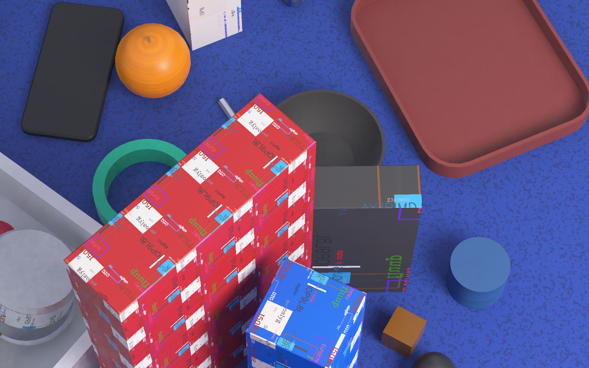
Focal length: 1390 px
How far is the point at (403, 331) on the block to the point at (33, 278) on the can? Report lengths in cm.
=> Around 32.1 centimetres, point to point.
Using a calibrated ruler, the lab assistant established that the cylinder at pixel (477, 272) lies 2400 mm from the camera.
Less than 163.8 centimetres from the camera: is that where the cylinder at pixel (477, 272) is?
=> No.
